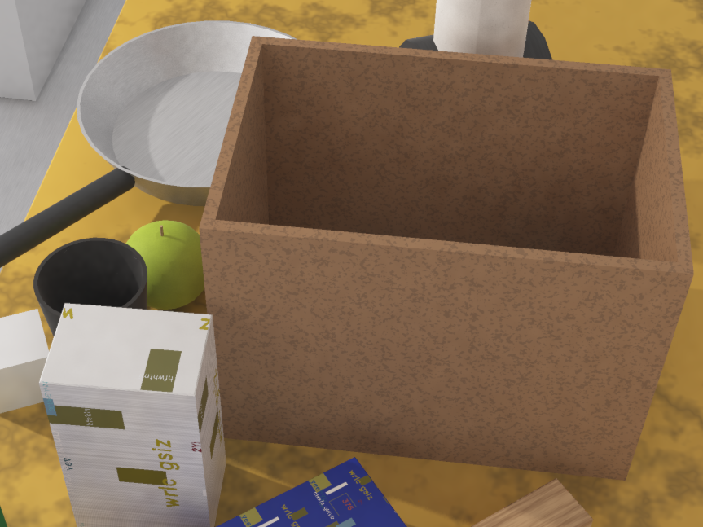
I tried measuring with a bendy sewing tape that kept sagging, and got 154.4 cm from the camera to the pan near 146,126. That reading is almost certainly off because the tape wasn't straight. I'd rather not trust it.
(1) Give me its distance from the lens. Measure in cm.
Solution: 115
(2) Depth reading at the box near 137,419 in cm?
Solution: 75.4
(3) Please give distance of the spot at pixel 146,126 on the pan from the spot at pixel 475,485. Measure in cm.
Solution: 48.2
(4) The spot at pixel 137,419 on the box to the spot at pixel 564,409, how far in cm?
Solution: 29.2
